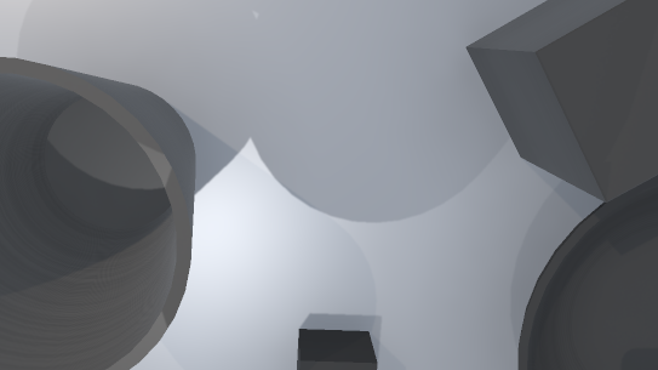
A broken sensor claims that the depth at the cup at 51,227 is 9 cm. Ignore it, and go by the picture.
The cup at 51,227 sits 20 cm from the camera.
